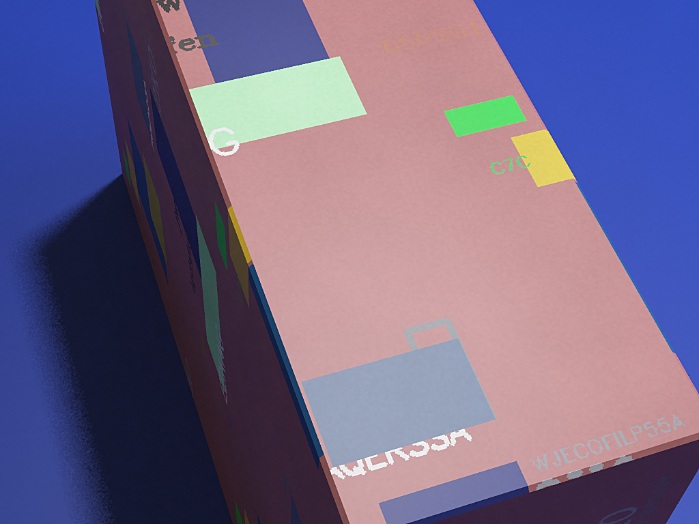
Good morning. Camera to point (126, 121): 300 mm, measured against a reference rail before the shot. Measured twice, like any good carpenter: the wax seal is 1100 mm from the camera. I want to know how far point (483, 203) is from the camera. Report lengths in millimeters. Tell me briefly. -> Along the camera's viewing axis, point (483, 203) is 180 mm out.
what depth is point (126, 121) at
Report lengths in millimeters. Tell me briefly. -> The range from the camera to point (126, 121) is 300 mm.
